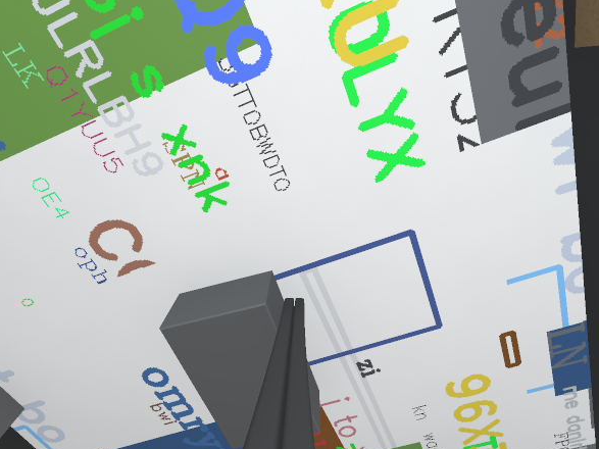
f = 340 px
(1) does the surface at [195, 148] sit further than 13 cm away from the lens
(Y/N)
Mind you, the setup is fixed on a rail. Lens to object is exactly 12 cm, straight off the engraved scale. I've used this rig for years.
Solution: N
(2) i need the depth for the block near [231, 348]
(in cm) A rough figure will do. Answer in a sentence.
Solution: It's 13 cm away.
